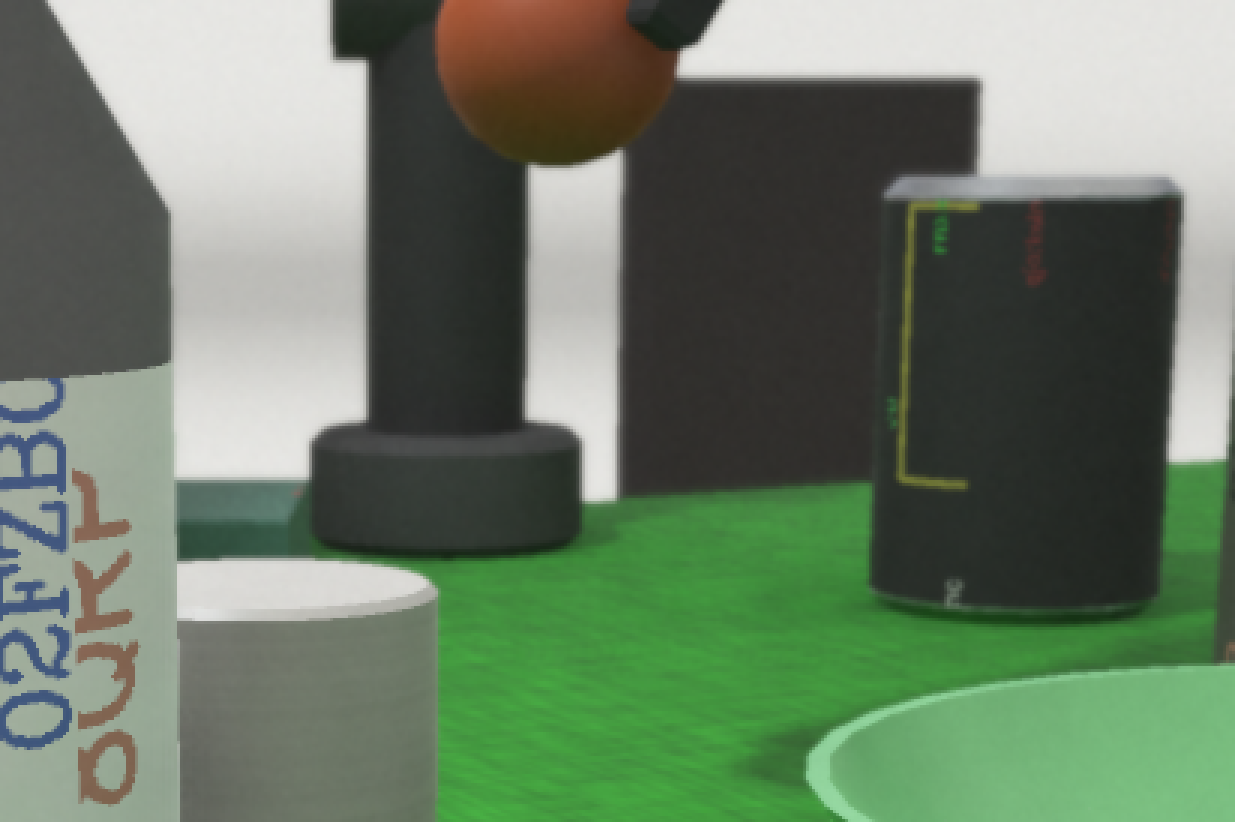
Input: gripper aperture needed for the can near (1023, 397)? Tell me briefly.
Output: The can near (1023, 397) measures 2.8 inches across.
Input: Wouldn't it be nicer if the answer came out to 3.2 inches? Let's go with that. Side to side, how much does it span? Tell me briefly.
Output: The width across the can near (1023, 397) works out to 2.8 inches.
